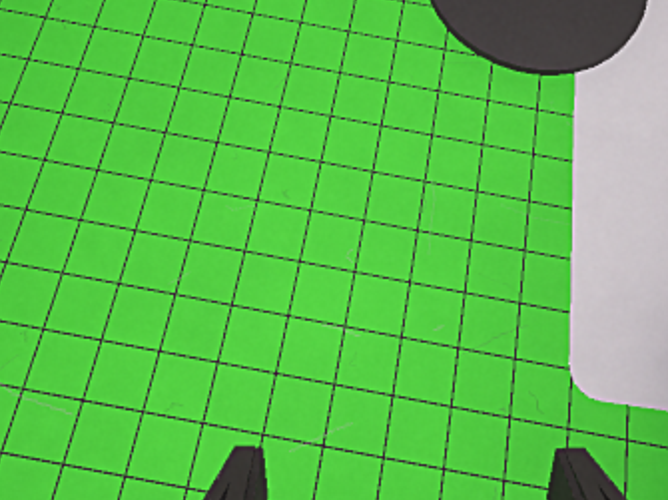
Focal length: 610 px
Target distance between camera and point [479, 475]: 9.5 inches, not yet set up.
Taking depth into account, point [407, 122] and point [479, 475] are 5.4 inches apart.
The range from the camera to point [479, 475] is 8.3 inches.
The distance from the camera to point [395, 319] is 8.9 inches.
